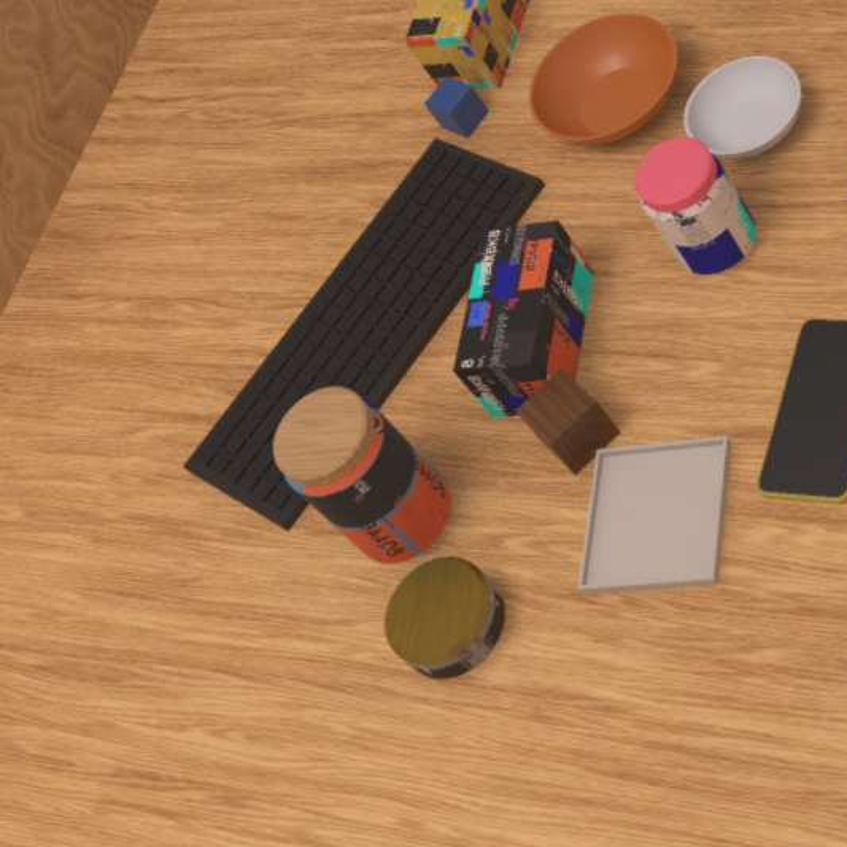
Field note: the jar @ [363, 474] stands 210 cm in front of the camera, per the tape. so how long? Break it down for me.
Distance = 210.0 cm (your figure)
Edges: (293, 406), (432, 545)
Size in the image = √((432 − 293)² + (545 − 406)²) = 197 px
Focal length ≈ 2010 px
Physical size = distance × size in the image ÷ focal length = 210.0 × 197 ÷ 2010 = 20.6 cm
